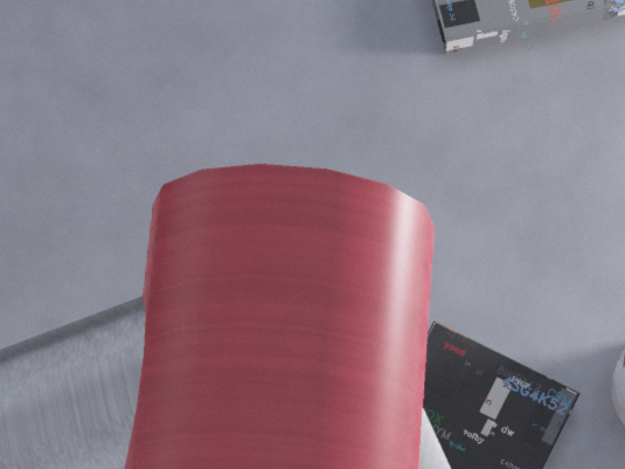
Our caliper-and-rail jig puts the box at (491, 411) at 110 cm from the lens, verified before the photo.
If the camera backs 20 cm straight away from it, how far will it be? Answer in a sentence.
It works out to 130 cm.
